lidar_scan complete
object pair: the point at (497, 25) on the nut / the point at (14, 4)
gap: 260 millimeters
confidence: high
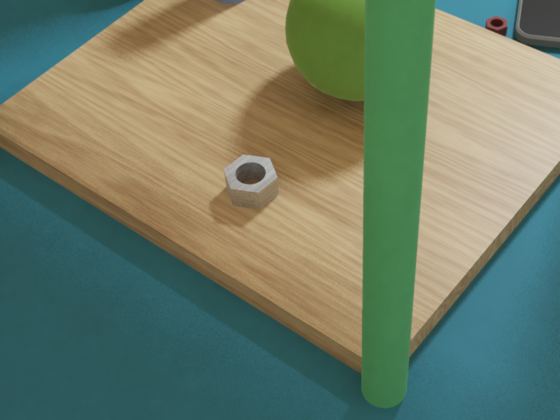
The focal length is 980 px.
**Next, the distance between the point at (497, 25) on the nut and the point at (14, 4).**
260 millimeters

